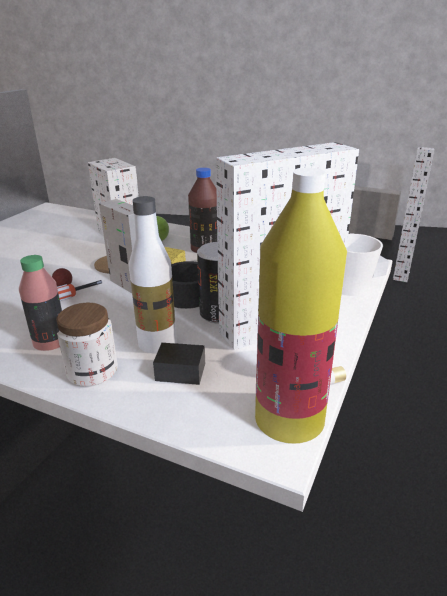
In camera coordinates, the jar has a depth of 62cm.
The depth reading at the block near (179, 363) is 65cm.
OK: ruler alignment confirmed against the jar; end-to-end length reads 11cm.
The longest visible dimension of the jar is 11cm.
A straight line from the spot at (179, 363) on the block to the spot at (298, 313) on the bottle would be 23cm long.
